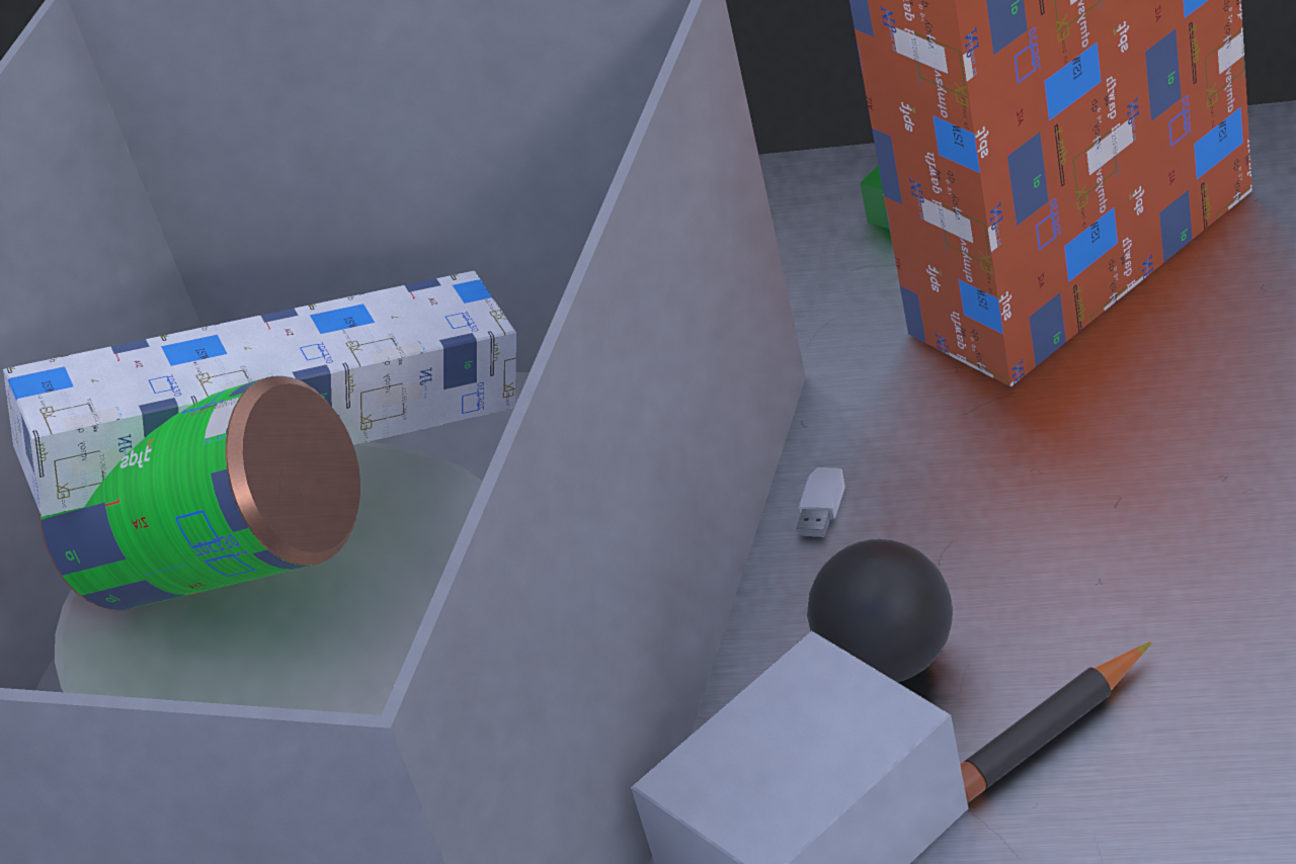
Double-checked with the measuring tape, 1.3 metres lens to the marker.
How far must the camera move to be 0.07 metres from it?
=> It works out to 1.23 metres.
